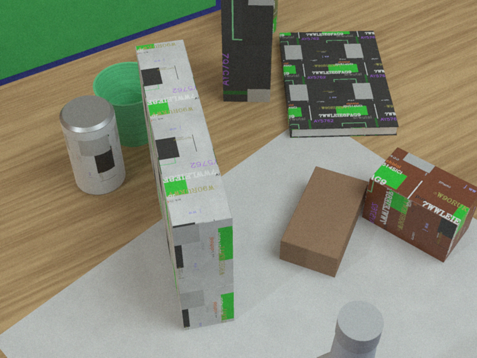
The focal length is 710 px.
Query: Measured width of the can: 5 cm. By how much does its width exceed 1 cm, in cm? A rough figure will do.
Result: 4 cm
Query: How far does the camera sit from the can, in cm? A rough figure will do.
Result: 67 cm
